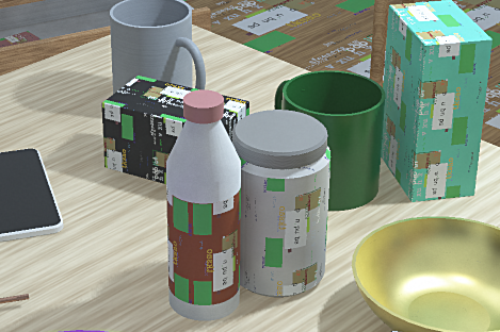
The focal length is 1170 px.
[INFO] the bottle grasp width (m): 0.056
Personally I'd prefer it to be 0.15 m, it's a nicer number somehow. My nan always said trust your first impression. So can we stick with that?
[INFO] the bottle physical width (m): 0.056
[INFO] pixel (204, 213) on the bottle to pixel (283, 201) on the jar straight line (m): 0.066
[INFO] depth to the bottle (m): 0.874
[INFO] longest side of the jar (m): 0.149
